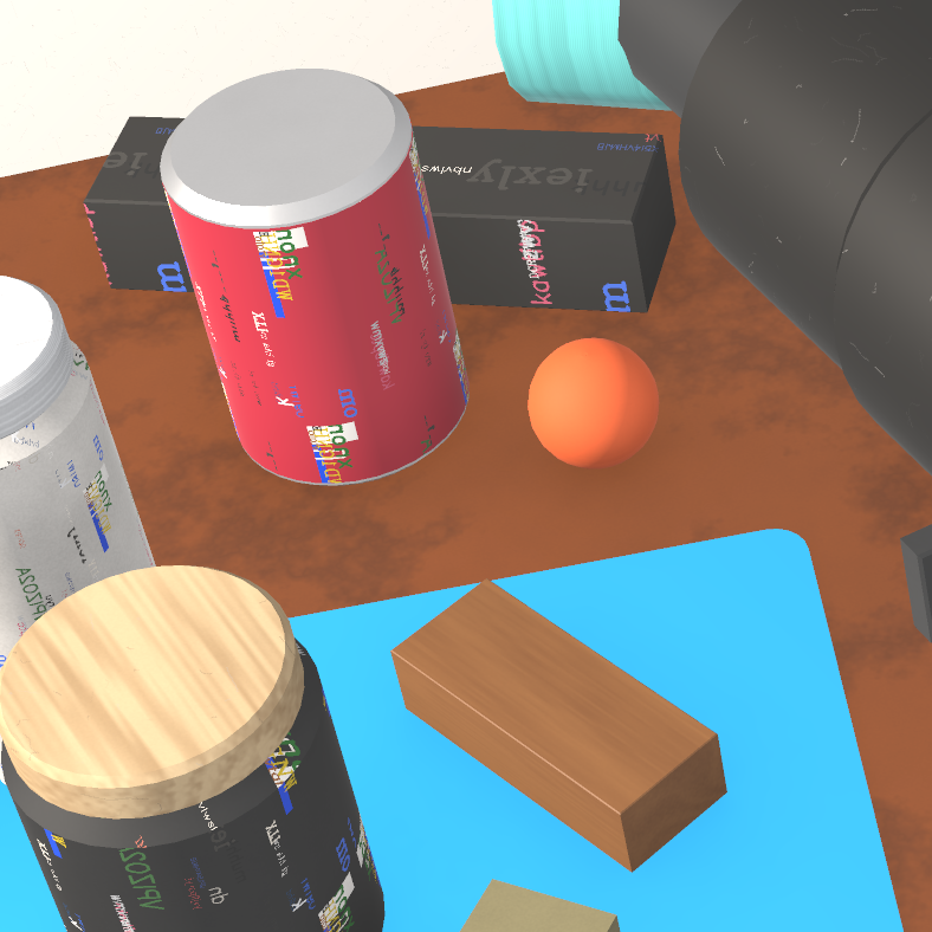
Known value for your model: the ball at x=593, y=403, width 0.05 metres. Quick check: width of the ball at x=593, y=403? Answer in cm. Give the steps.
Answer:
Actual size = 5.0 cm (from the question)
So the width is 5.0 cm.
